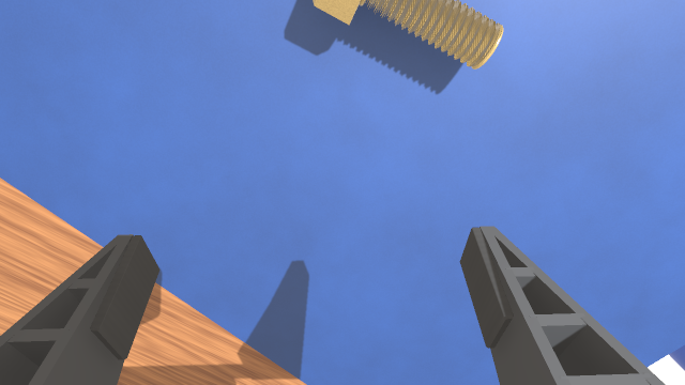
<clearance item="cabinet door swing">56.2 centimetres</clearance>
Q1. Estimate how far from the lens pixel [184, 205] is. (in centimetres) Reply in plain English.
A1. Measured from the camera, pixel [184, 205] is 20.7 centimetres away.

